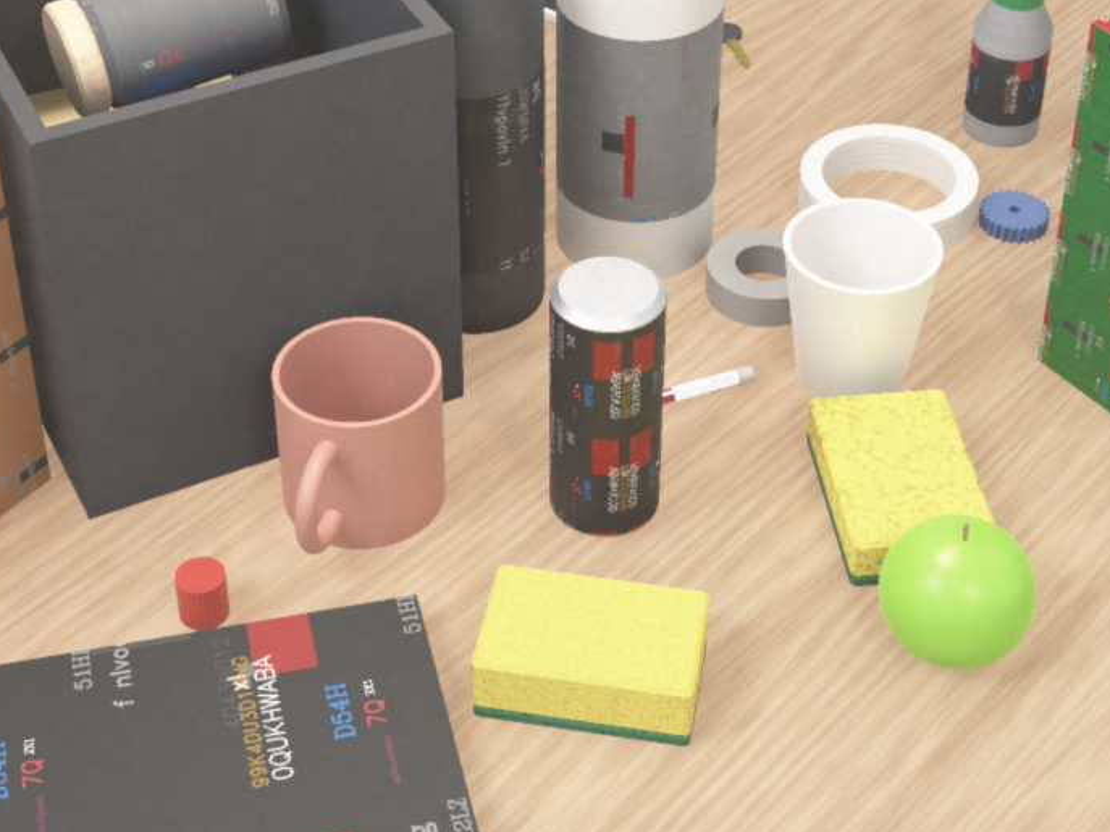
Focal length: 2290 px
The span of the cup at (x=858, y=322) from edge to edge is 68 millimetres.
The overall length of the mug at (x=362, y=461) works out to 109 millimetres.
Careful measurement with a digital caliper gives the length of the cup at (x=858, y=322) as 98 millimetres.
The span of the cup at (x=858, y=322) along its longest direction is 98 millimetres.
